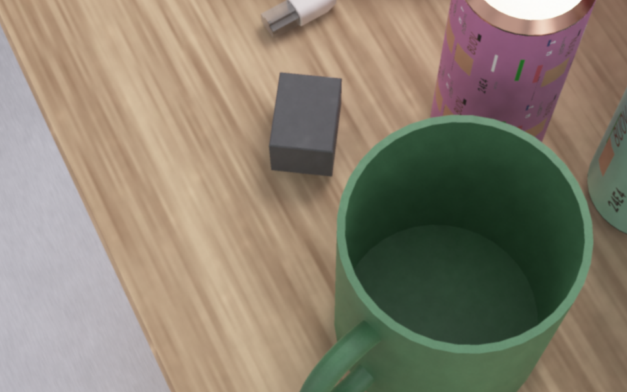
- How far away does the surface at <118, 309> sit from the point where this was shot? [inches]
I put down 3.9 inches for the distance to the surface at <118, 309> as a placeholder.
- 59.8 inches
